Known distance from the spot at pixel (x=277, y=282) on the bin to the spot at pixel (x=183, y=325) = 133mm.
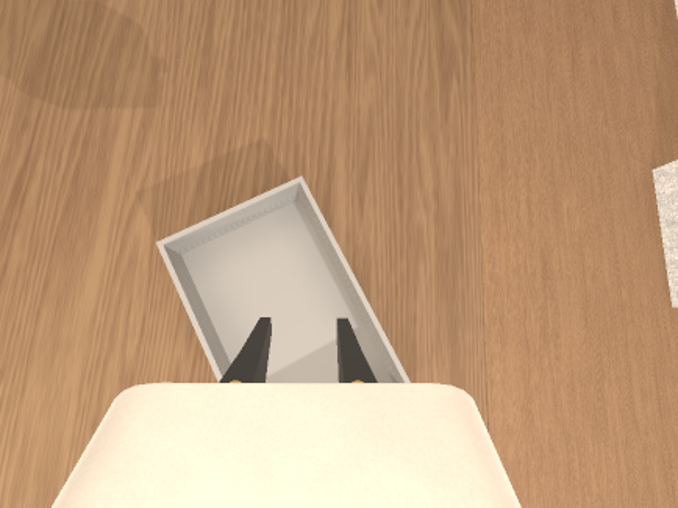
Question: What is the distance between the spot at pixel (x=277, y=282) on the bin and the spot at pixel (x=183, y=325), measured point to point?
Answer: 133mm

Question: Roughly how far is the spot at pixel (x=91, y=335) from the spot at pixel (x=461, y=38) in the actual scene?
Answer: 706mm

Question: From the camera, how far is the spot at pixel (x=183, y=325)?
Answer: 497mm

